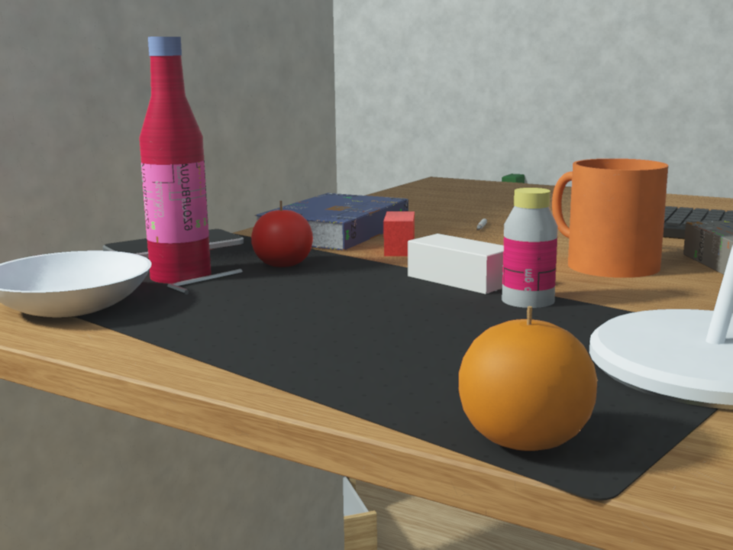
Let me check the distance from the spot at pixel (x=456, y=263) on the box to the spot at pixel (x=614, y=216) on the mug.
162 mm
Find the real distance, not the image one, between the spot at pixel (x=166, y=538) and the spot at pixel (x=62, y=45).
752 mm
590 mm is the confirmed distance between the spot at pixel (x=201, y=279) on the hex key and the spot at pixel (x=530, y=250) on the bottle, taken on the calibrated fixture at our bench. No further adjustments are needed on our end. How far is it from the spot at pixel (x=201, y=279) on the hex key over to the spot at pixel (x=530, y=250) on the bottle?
590 mm
